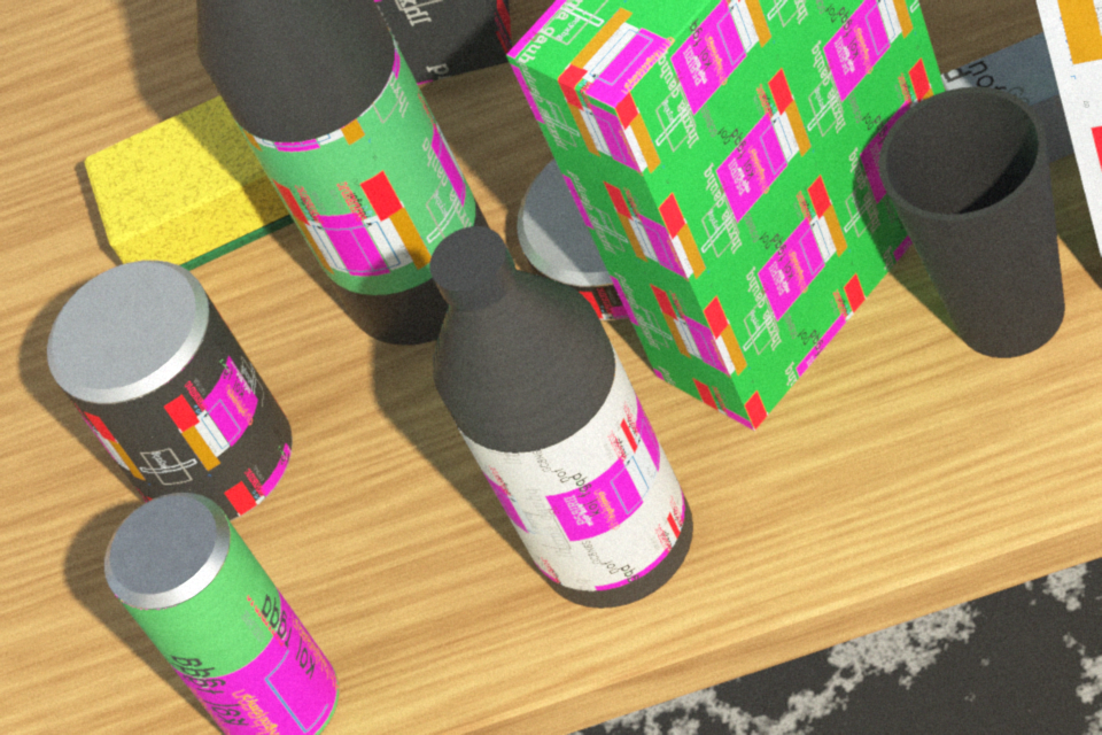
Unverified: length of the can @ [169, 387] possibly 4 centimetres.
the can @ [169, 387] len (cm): 13
